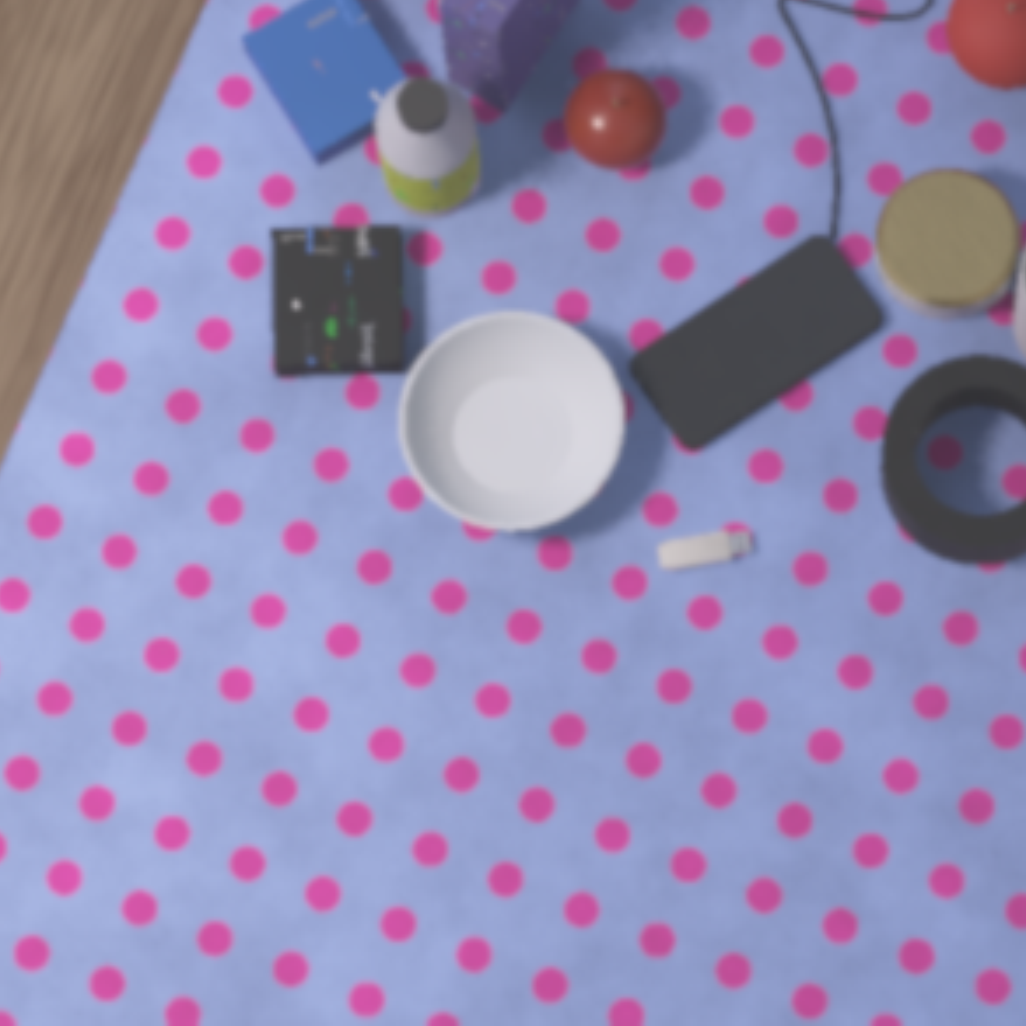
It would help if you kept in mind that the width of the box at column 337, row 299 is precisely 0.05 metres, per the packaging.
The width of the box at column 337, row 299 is 0.05 metres.
